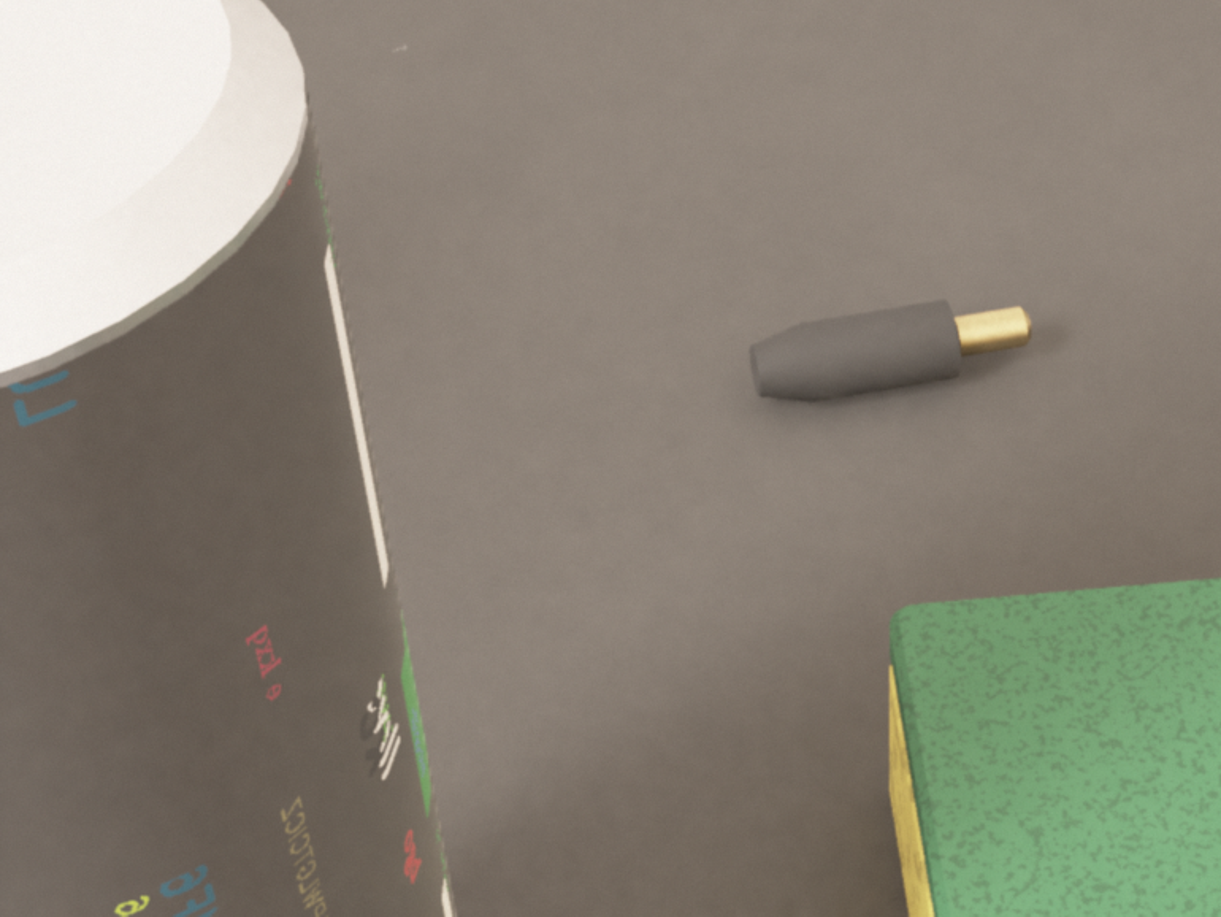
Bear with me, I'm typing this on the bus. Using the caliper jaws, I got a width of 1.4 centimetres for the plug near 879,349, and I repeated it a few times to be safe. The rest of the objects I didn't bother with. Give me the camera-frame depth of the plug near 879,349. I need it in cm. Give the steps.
Real size ≈ 1.4 cm, as given
Edges: (884, 308), (897, 386)
Size in the image = √((897 - 884)² + (386 - 308)²) = 79 px
Focal length ≈ 2430 px
Depth = focal length × real size / size in the image = 2430 × 1.4 / 79 = 43.1 cm
